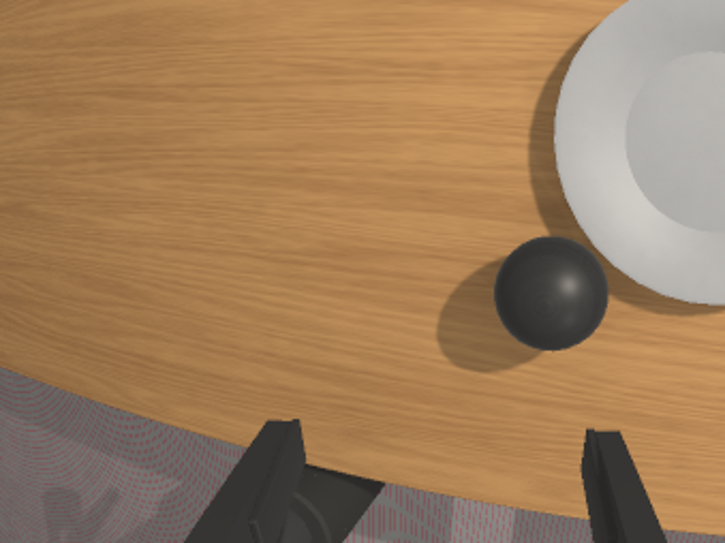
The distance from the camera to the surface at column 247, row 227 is 455 millimeters.
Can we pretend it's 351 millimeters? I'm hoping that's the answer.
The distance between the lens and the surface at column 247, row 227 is 455 millimeters.
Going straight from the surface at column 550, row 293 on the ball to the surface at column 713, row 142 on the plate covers 139 millimeters.
